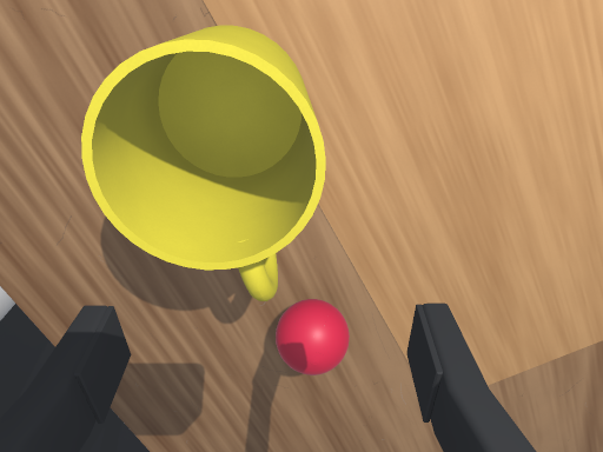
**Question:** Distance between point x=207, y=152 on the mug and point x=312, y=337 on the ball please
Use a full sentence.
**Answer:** The straight-line distance between point x=207, y=152 on the mug and point x=312, y=337 on the ball is 111 millimetres.

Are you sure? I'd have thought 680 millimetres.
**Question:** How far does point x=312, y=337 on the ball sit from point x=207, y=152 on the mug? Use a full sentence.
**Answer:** Between point x=207, y=152 on the mug and point x=312, y=337 on the ball, the distance is 111 millimetres.

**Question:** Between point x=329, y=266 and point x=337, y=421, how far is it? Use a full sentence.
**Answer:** The vector from point x=337, y=421 to point x=329, y=266 has a length of 135 millimetres.

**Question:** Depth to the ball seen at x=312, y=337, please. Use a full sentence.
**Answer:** Along the camera's viewing axis, the ball seen at x=312, y=337 is 231 millimetres out.

